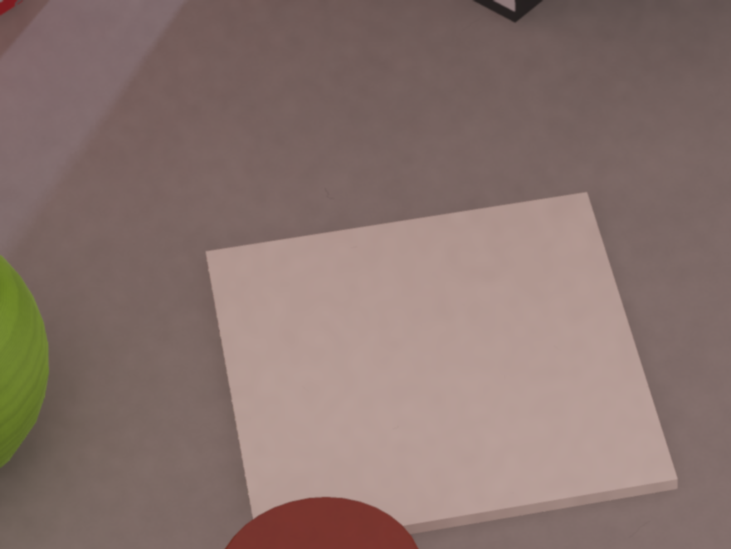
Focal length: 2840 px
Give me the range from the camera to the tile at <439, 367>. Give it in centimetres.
74.4 cm

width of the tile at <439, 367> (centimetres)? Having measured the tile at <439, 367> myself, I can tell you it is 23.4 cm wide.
23.4 cm

